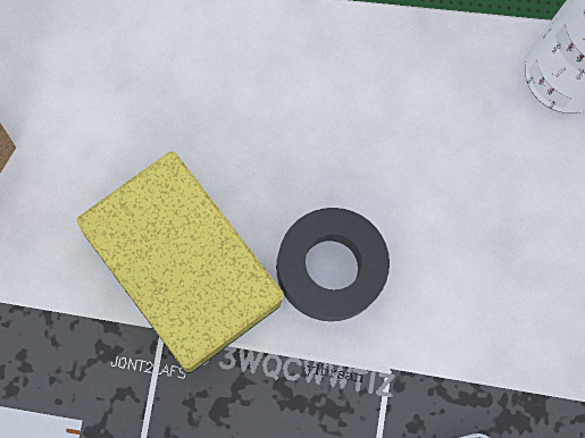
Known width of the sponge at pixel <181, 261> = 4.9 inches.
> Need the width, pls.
4.9 inches
